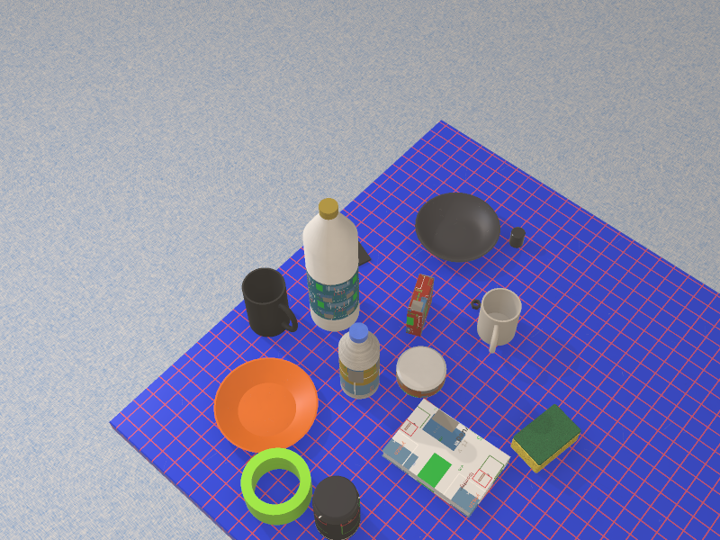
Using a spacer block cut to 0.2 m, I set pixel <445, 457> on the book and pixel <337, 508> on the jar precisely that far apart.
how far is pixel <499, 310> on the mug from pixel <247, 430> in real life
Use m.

Around 0.4 m

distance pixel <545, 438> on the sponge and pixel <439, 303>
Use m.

Around 0.3 m

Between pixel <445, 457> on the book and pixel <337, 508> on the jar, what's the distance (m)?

0.2 m

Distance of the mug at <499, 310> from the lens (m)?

Around 1.5 m

